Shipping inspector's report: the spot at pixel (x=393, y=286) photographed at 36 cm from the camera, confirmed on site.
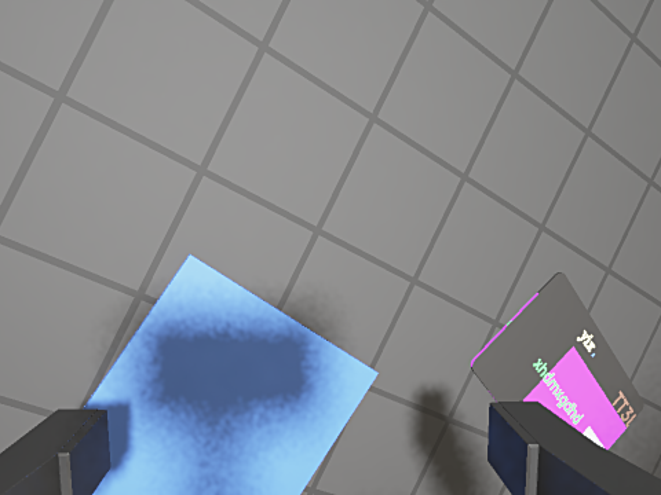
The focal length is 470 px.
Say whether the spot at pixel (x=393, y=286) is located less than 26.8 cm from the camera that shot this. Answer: no
